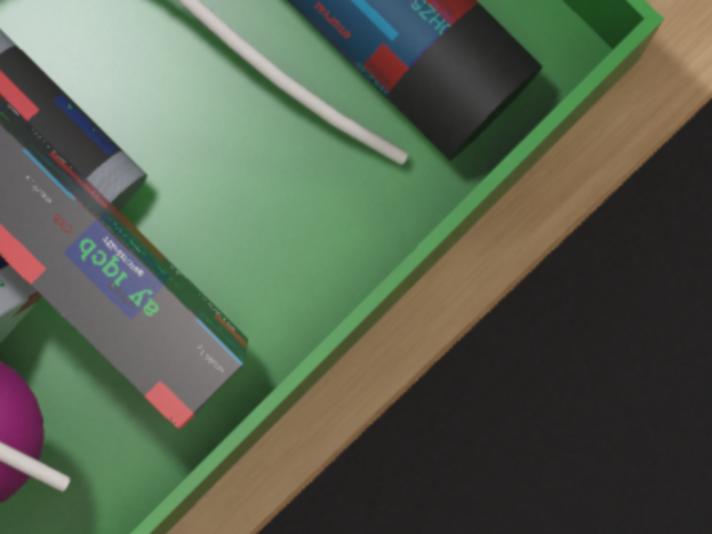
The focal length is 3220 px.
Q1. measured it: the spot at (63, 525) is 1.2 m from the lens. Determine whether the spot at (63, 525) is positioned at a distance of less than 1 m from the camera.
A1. No.

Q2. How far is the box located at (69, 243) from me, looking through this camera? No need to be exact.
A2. About 1.1 m.

